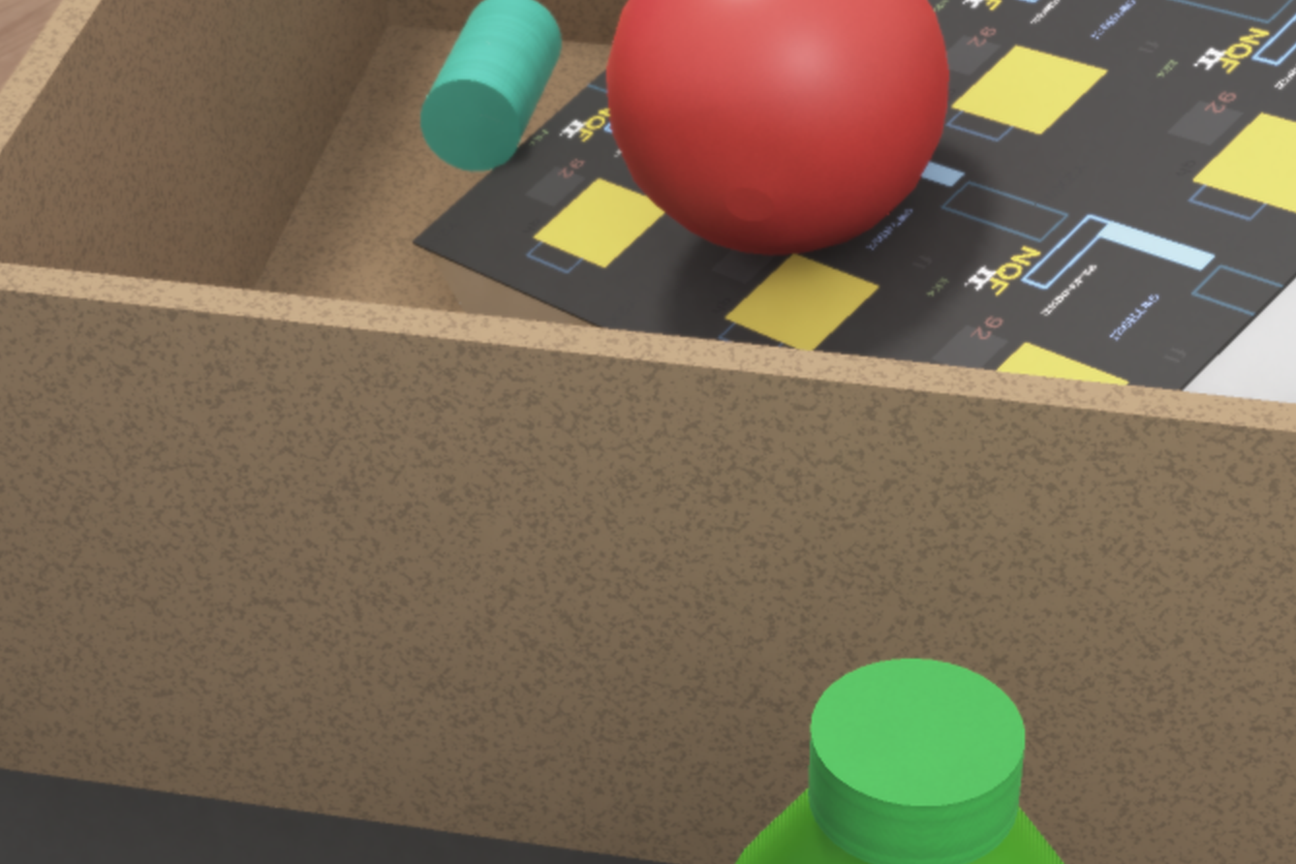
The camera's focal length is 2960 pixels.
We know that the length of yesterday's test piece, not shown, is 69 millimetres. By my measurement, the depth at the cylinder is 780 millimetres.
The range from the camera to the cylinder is 780 millimetres.
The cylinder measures 26 millimetres across.
